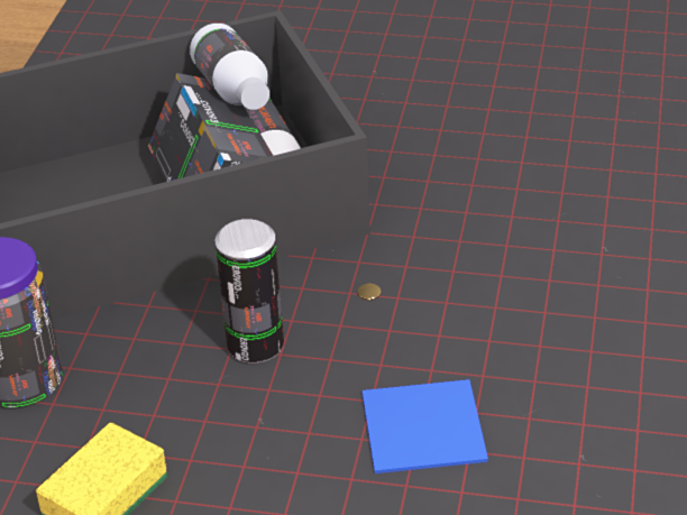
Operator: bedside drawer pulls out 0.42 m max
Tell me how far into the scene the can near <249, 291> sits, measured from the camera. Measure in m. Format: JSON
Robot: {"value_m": 1.42}
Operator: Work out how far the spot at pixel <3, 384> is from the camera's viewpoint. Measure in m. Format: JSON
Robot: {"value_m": 1.42}
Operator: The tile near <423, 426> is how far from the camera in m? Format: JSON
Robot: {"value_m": 1.4}
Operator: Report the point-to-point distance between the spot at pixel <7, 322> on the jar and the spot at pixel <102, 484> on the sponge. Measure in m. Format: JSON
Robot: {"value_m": 0.17}
